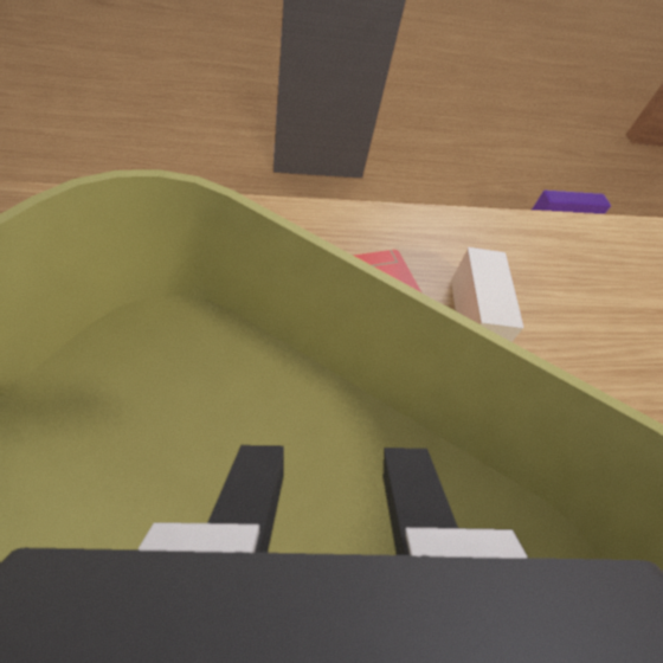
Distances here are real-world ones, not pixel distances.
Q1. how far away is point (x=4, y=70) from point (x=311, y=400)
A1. about 226 centimetres

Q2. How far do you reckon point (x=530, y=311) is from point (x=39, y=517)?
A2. about 29 centimetres

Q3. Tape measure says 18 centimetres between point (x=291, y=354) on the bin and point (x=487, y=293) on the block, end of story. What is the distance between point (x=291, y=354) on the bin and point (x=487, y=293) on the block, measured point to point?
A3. 18 centimetres

